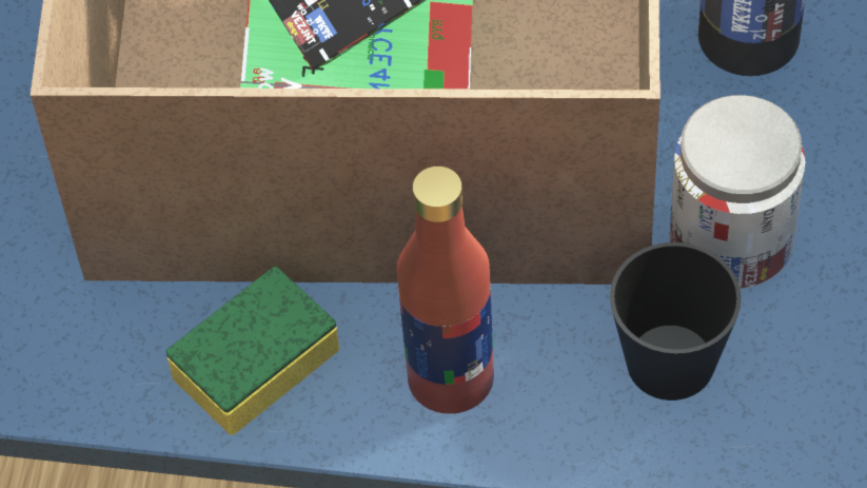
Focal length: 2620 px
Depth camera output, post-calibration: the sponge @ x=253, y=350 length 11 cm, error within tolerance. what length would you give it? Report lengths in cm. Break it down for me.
True size = 11.0 cm (your figure)
There's nothing to calculate: the length is 11.0 cm.
